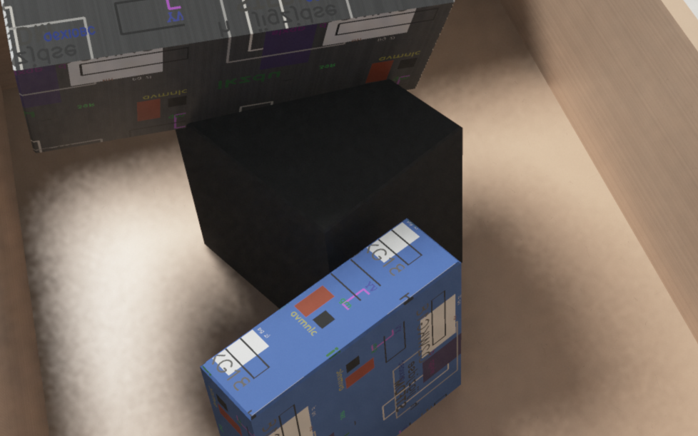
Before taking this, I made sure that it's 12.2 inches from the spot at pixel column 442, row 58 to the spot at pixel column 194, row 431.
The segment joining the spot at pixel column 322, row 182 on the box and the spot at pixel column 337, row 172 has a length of 0.4 inches.
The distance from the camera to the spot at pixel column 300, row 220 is 23 inches.
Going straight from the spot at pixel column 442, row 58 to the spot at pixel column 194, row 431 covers 12.2 inches.
